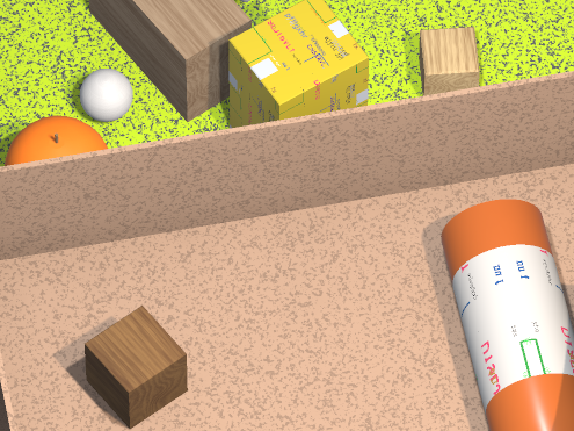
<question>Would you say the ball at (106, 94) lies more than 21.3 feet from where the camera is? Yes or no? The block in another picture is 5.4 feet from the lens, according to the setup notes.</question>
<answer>No</answer>
